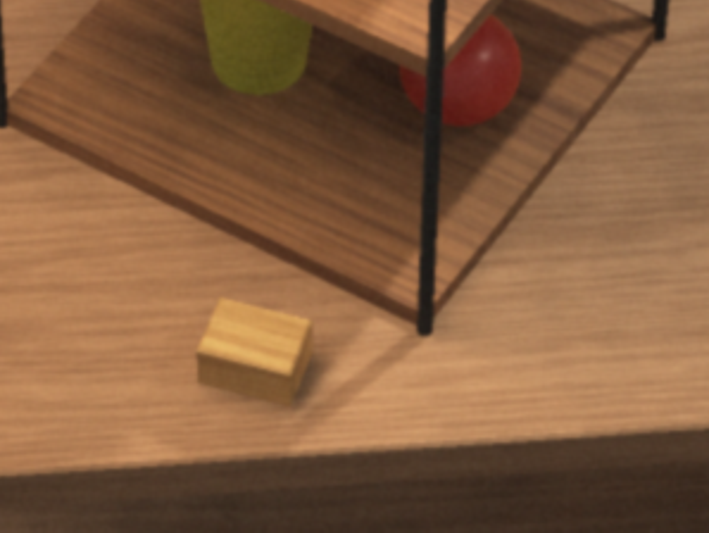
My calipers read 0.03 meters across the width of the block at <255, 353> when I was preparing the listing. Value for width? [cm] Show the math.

Real span = 3.0 cm (given)
There's nothing to calculate: the width is 3.0 cm.
